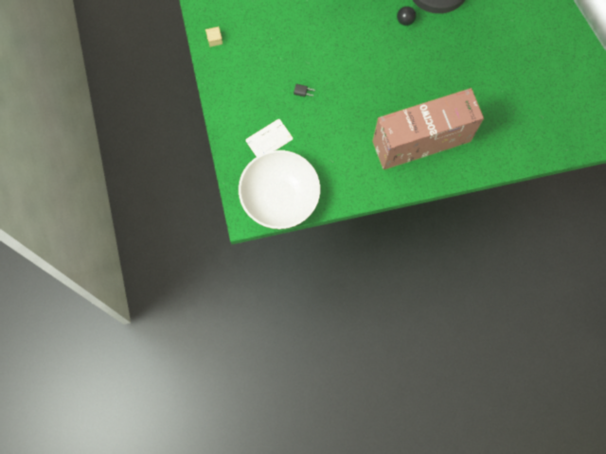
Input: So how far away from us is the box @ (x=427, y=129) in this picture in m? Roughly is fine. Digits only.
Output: 1.8
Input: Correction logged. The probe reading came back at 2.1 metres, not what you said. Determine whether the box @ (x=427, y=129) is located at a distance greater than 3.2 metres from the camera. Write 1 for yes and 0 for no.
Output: 0
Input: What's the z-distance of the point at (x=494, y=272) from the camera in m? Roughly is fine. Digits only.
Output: 3
